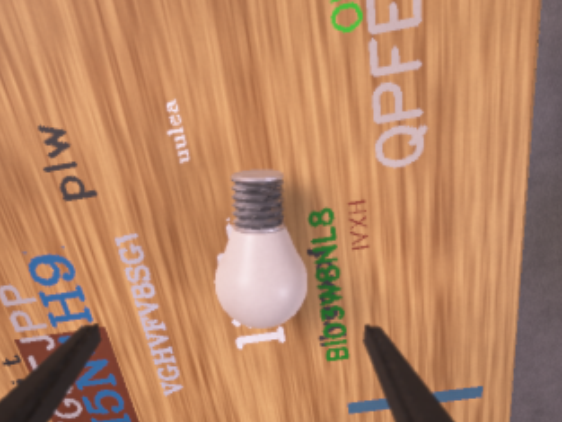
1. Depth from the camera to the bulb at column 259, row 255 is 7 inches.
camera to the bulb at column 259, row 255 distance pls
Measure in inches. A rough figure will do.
7
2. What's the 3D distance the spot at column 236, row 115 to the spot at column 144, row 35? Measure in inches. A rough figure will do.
2
